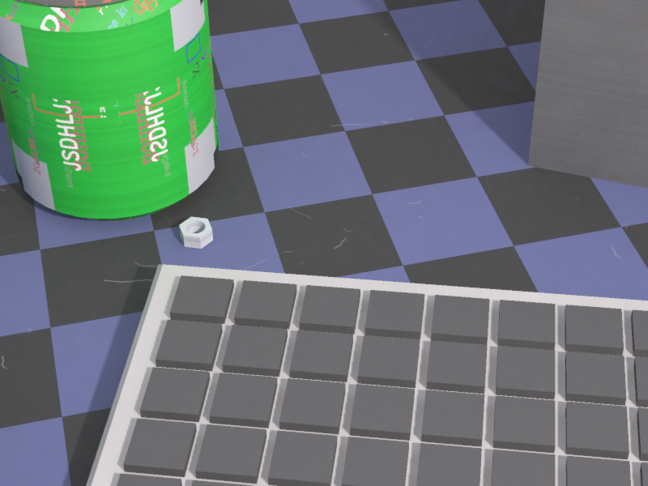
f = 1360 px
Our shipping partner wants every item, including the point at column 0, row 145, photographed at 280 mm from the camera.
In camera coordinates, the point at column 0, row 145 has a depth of 486 mm.
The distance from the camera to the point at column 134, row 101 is 418 mm.
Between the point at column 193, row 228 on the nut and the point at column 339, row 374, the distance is 95 mm.
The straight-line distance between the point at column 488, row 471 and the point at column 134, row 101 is 158 mm.
